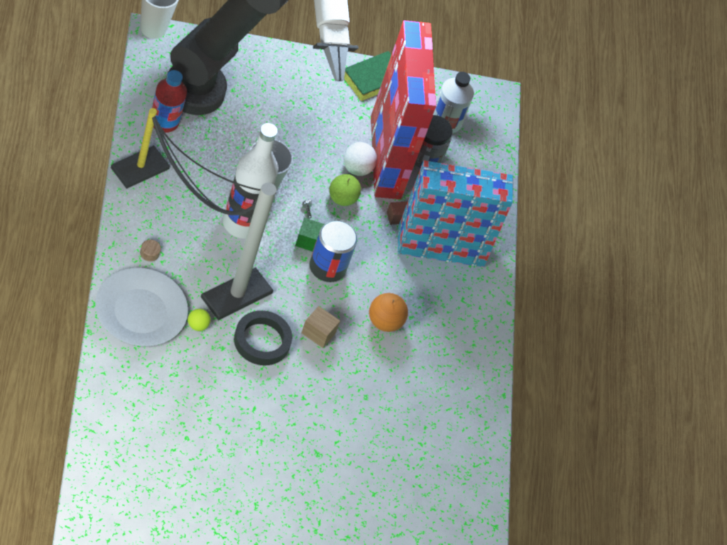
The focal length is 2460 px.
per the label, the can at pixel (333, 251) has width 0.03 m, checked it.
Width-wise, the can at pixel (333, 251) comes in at 0.03 m.
